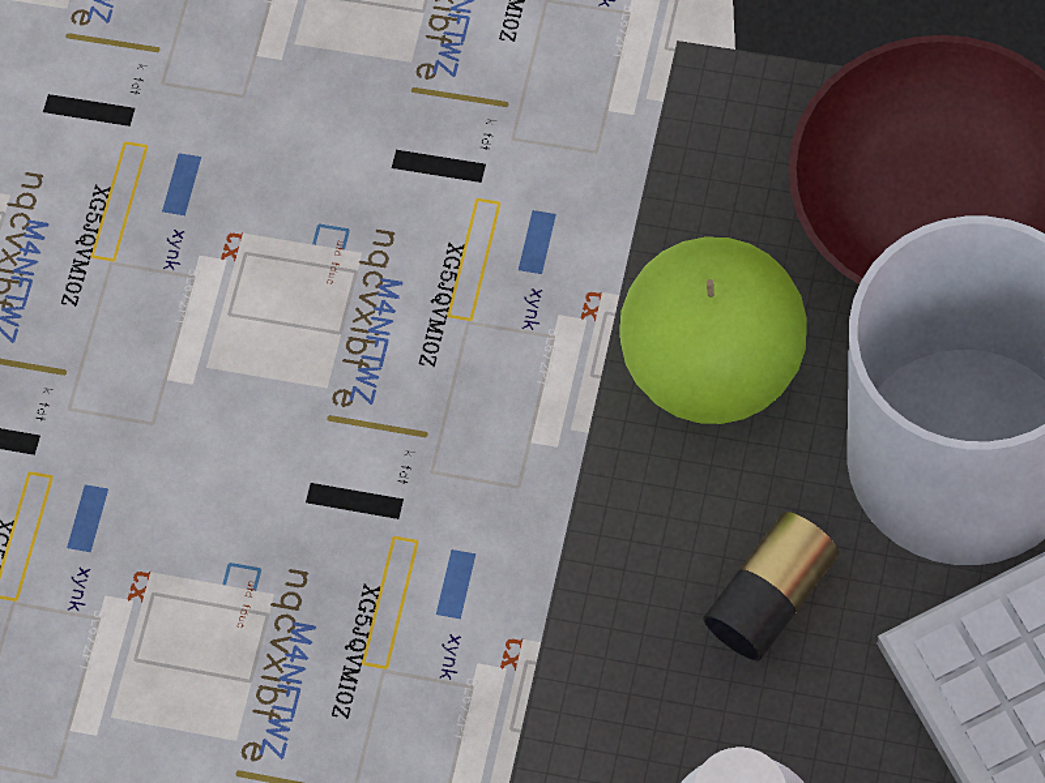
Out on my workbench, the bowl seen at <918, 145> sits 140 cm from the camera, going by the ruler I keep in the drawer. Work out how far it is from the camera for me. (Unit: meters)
Relative to the camera, the bowl seen at <918, 145> sits at a depth of 1.4m.

